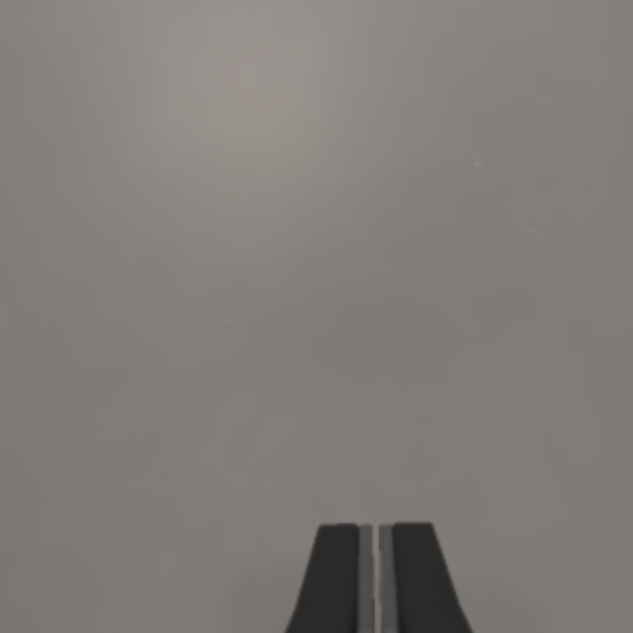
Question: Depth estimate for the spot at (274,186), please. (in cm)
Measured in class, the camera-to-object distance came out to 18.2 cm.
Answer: 18.2

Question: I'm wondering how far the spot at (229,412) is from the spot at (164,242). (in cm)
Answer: 5.3

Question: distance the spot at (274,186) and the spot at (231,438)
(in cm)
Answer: 7.6

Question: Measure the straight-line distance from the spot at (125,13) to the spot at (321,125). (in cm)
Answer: 5.4

